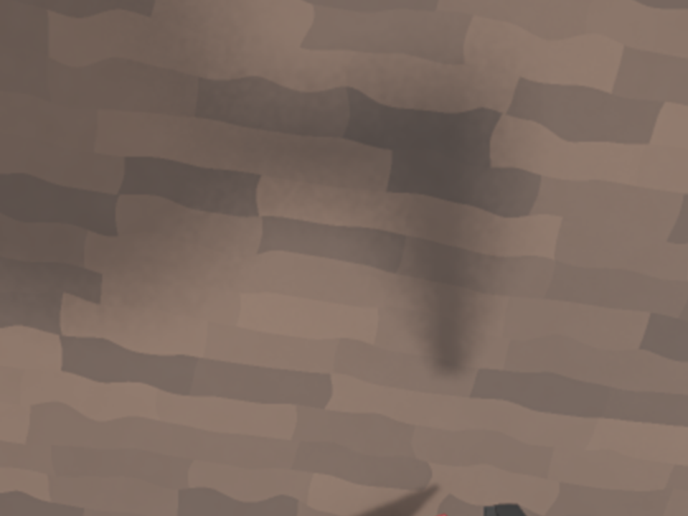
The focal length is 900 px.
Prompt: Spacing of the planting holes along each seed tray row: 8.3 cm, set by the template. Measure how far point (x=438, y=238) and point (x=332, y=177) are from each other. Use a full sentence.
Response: From point (x=438, y=238) to point (x=332, y=177) it is 2.3 cm.

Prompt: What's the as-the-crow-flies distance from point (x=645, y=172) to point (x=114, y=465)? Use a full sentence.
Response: The direct distance between point (x=645, y=172) and point (x=114, y=465) works out to 12.2 cm.

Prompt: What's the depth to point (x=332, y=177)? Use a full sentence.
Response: The camera is separated from point (x=332, y=177) by 16.5 cm.

